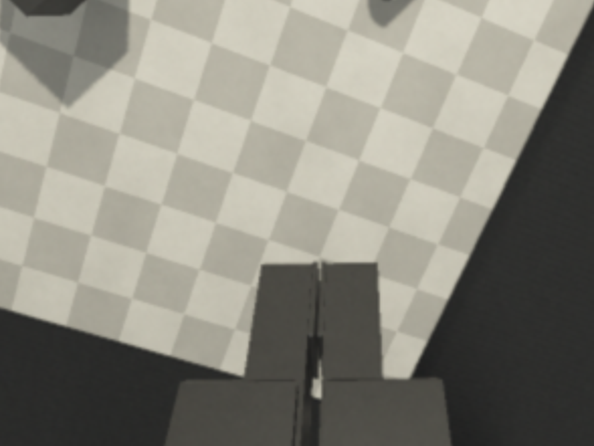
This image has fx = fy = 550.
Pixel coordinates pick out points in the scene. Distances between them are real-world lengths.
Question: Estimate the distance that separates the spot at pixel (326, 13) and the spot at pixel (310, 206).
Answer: around 0.137 metres

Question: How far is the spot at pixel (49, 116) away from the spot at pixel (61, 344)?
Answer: around 1.141 metres

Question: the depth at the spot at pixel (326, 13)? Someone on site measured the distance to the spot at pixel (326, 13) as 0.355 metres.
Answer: 0.355 metres

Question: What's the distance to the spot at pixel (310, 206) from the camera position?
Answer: around 0.407 metres

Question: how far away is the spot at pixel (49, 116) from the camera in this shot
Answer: around 0.391 metres

